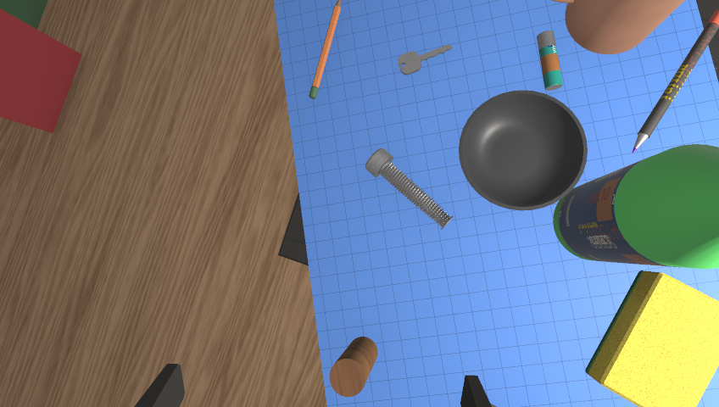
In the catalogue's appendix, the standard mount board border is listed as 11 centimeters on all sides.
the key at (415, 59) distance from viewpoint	39.2 centimeters
